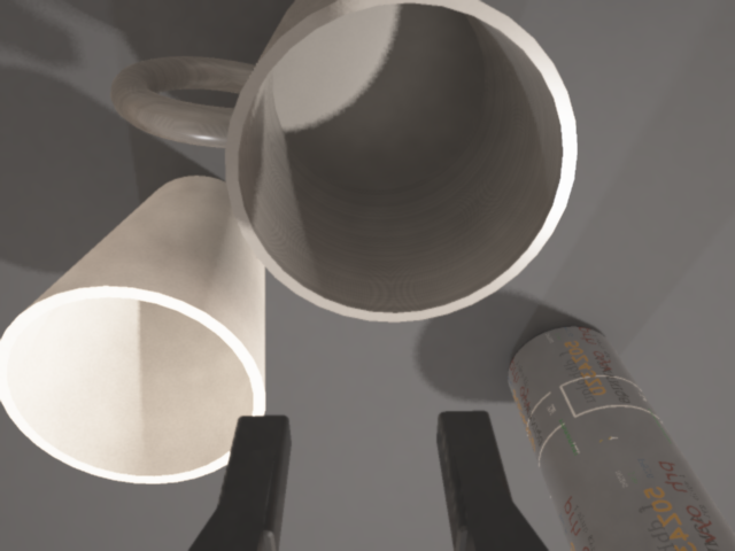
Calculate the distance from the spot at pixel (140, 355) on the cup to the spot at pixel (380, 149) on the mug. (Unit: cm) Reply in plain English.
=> ~11.8 cm
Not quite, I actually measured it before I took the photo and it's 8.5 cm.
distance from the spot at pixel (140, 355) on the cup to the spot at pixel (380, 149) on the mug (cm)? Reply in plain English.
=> You said it's 8.5 cm.
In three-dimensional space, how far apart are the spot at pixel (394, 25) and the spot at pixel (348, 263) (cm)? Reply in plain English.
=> It comes to 6.3 cm.
